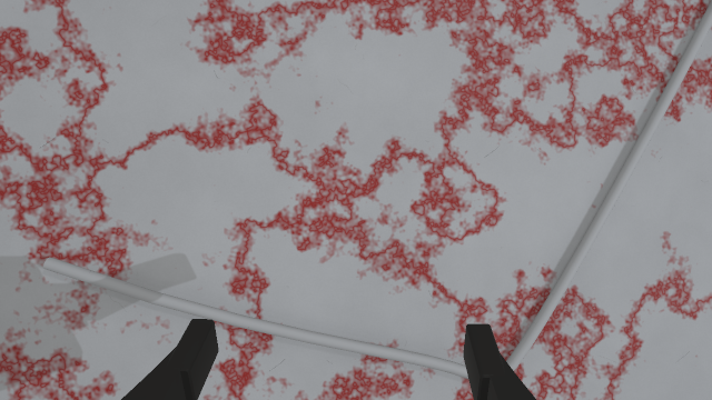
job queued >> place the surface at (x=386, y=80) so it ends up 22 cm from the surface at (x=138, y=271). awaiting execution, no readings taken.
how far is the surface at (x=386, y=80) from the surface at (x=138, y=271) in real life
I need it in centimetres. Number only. 15.6
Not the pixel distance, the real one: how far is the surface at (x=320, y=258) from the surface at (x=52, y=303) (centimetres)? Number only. 13.1
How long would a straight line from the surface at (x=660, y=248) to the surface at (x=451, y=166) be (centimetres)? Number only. 12.5
